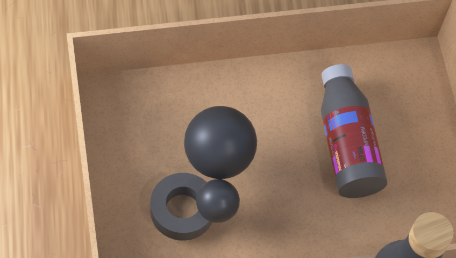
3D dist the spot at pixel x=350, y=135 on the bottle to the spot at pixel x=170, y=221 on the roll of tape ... 186mm
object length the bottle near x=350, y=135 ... 131mm
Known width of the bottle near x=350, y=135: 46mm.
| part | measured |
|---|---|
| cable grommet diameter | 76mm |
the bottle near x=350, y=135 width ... 46mm
